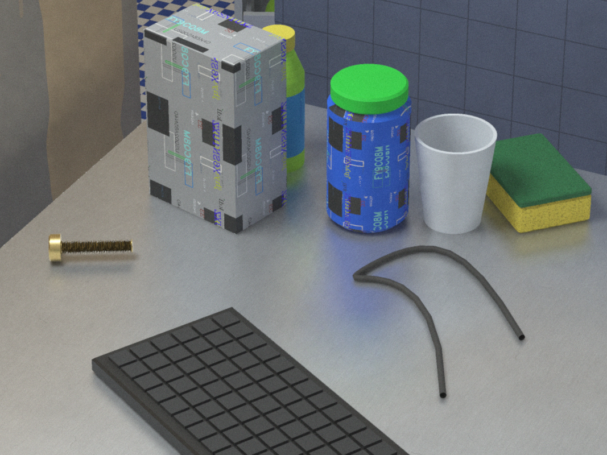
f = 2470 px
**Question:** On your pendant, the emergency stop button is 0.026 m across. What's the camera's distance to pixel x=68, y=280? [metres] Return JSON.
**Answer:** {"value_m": 2.03}

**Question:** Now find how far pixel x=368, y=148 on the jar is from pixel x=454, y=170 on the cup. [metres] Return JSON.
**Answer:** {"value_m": 0.07}

